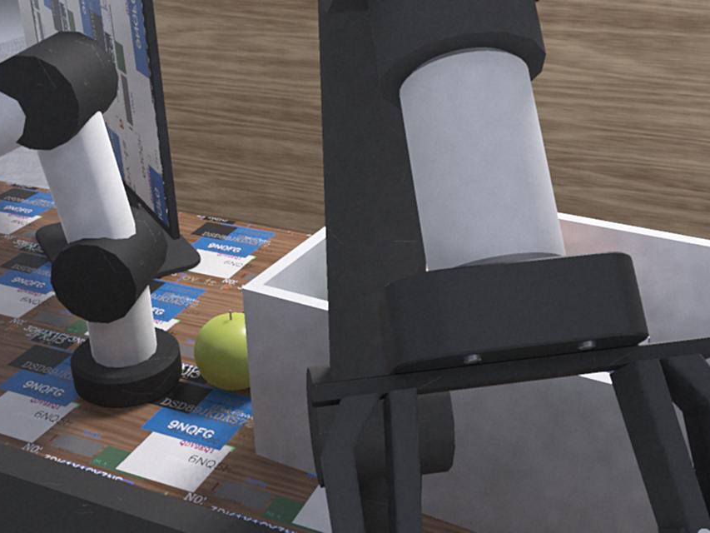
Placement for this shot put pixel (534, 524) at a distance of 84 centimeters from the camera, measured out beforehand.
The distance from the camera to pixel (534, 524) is 84 centimeters.
